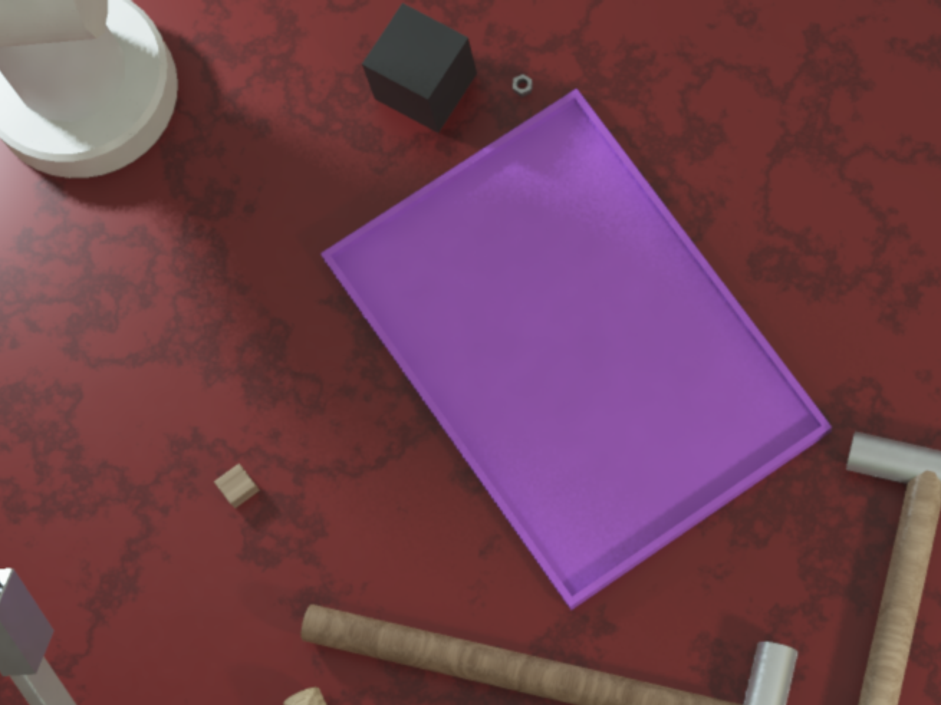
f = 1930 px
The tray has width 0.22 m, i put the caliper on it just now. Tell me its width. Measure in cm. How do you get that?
True size = 22.0 cm, as given
So the width is 22.0 cm.
